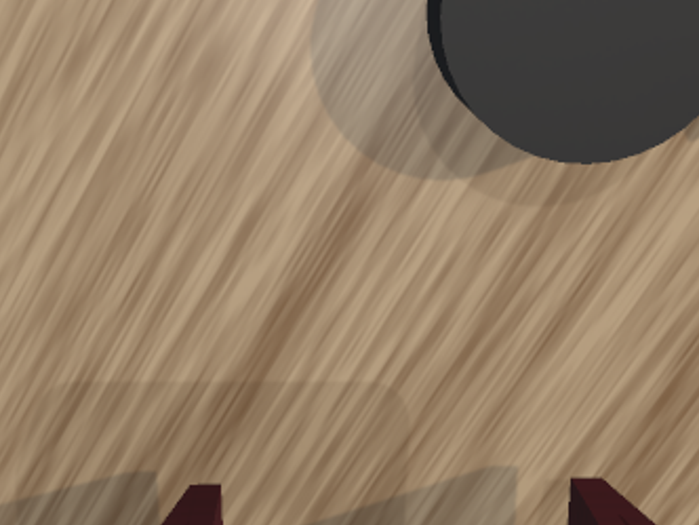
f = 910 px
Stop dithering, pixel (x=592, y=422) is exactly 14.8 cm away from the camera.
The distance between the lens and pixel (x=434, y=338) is 14.3 cm.
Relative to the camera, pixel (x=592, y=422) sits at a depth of 14.8 cm.
